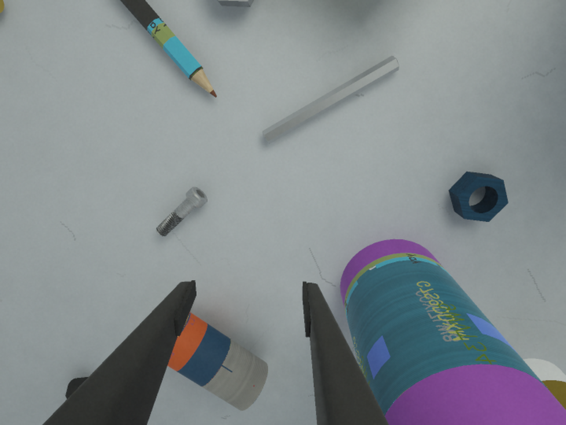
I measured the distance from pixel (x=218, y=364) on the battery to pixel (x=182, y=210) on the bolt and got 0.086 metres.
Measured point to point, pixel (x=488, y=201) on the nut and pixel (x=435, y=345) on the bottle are 0.097 metres apart.
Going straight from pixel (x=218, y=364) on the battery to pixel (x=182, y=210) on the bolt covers 0.086 metres.
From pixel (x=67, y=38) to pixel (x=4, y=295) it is 0.153 metres.
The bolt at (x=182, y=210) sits 0.18 metres from the camera.
